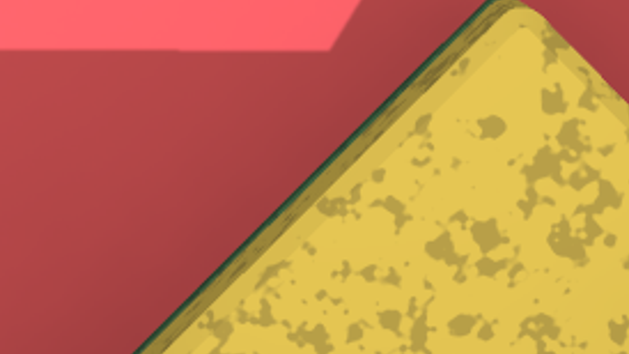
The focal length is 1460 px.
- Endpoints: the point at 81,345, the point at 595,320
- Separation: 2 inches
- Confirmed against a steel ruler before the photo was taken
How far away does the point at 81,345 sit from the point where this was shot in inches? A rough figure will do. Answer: 6
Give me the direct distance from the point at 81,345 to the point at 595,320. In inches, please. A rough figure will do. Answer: 2
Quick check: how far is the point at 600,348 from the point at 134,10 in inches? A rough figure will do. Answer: 2
